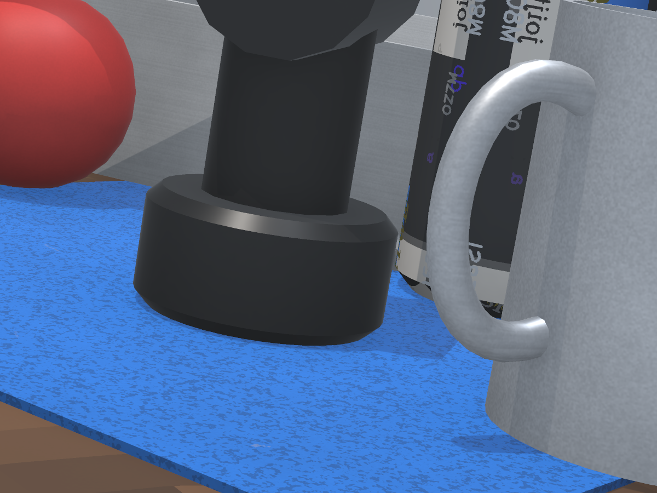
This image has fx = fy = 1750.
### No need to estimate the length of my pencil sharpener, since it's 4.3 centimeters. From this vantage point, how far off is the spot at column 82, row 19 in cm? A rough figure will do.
63

